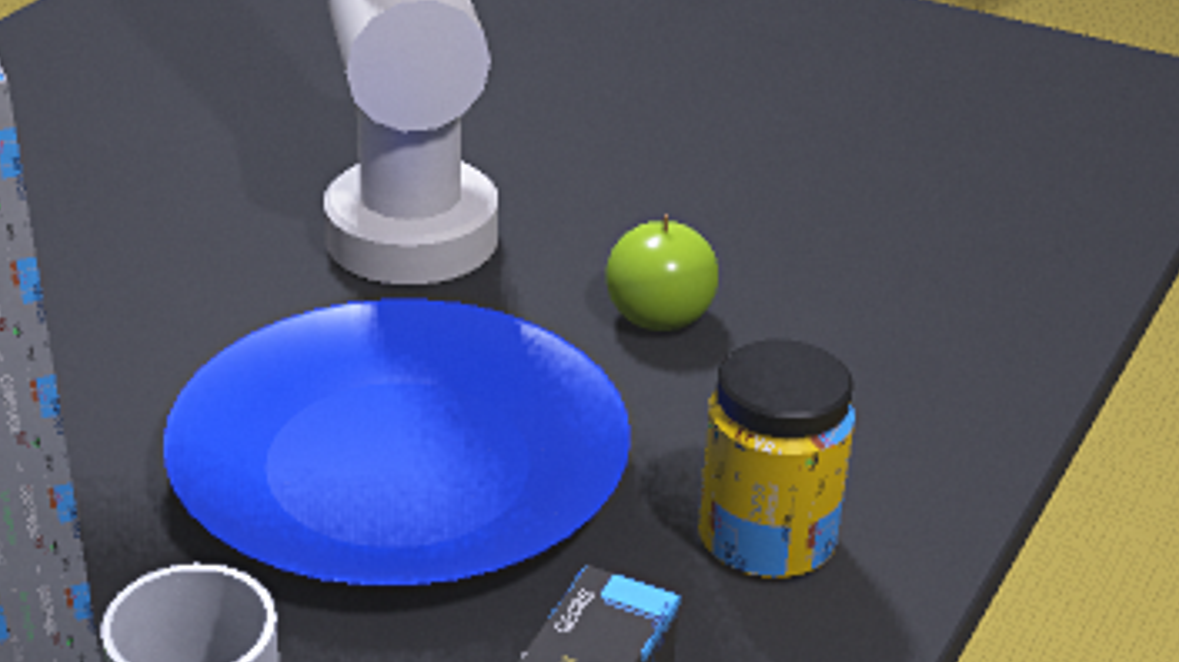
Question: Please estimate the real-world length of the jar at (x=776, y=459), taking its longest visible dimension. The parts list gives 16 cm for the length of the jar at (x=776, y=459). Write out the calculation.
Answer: Actual span = 16.0 cm (your figure)
No estimate is needed, so the answer is 16.0 cm.
